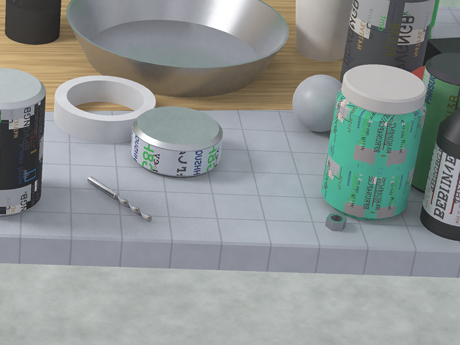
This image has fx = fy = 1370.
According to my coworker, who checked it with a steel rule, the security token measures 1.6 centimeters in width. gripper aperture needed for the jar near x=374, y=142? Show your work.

Depth ≈ 121.6 cm
Edge pixels: (330, 135), (418, 149)
Size in the image = √((418 - 330)² + (149 - 135)²) = 89 px
Actual size = depth × size in the image / focal length = 121.6 × 89 / 1370 = 7.9 cm
